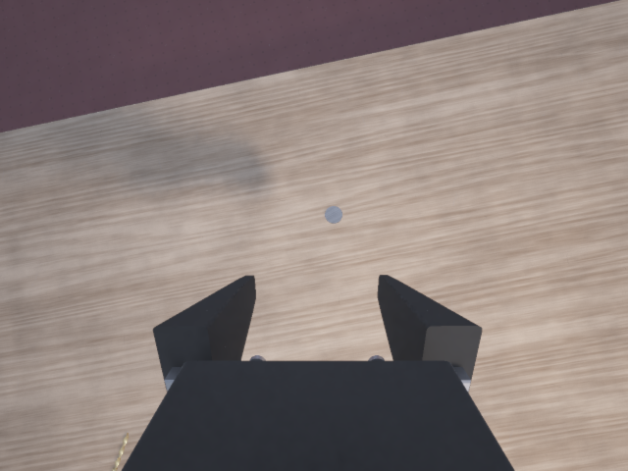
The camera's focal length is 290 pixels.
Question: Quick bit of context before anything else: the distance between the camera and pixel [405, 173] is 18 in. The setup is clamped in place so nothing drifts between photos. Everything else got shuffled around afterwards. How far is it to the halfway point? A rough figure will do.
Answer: That comes to 9 in.

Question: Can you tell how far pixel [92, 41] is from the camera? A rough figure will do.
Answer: That's 69 in.

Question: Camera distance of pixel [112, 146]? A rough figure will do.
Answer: 19 in.

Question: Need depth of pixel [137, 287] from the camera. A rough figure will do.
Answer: It's 18 in away.

